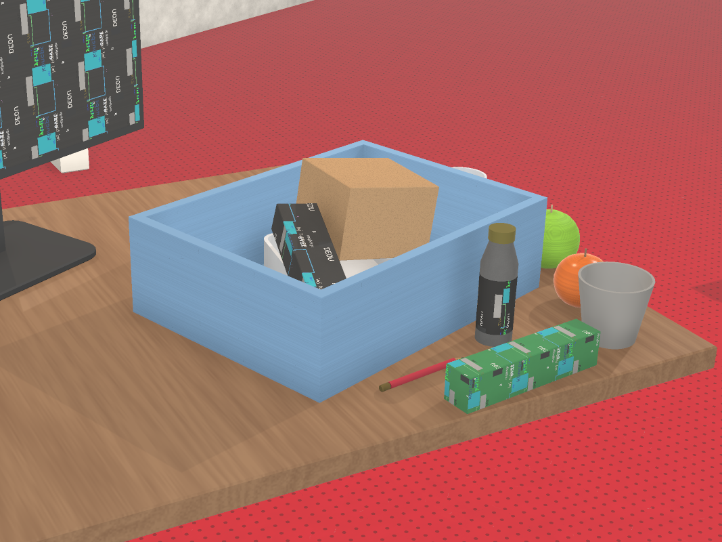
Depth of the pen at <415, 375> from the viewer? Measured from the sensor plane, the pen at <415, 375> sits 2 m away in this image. 2 m
